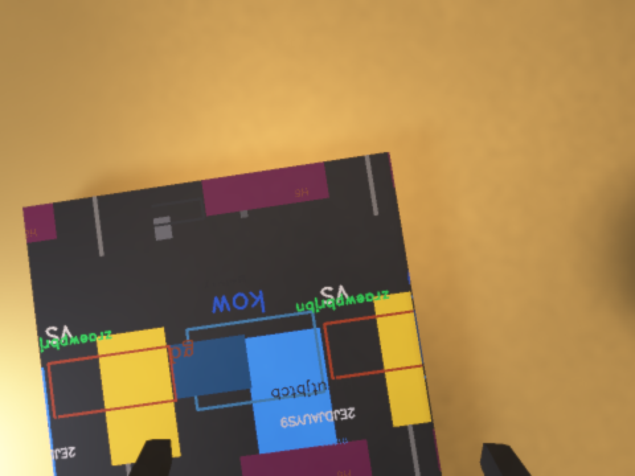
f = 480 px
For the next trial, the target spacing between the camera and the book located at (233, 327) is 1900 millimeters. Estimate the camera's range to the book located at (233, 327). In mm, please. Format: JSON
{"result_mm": 194}
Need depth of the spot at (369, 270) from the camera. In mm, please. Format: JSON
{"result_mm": 198}
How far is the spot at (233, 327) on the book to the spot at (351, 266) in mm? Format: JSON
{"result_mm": 54}
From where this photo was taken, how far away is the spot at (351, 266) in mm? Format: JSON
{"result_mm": 198}
